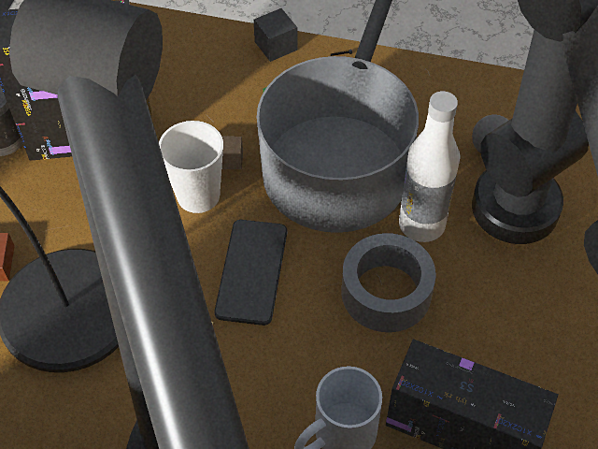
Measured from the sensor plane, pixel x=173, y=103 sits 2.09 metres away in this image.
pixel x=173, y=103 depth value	2.09 metres
